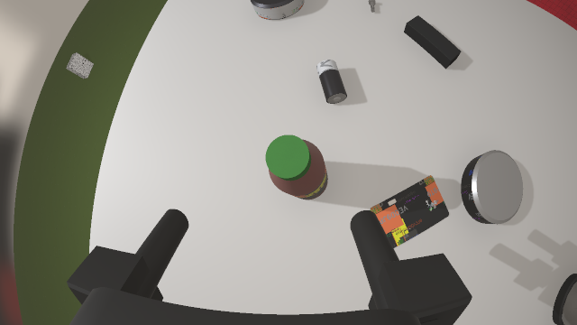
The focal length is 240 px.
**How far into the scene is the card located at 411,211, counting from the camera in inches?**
approx. 9.5 in

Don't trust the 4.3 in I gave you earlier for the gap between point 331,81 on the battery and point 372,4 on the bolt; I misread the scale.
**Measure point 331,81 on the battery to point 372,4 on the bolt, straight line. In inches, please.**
approx. 6.8 in

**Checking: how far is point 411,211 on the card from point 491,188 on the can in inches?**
approx. 3.9 in

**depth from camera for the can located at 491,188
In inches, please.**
approx. 7.6 in

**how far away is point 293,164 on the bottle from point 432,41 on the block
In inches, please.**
approx. 10.7 in

